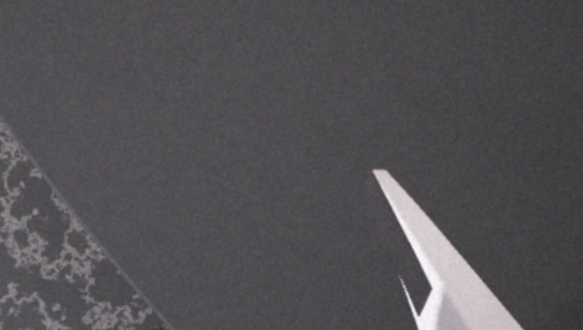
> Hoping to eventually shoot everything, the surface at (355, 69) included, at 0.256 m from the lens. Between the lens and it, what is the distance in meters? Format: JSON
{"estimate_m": 0.287}
